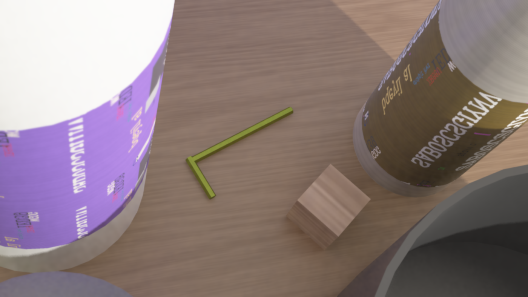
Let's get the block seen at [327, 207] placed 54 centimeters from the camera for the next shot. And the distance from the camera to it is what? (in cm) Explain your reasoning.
True span ≈ 3.2 cm
Endpoints: (304, 232), (350, 181)
Span in pixels = √((350 − 304)² + (232 − 181)²) = 69 px
Focal length ≈ 810 px
Distance = focal length × true span ÷ span in pixels = 810 × 3.2 ÷ 69 = 37.6 cm
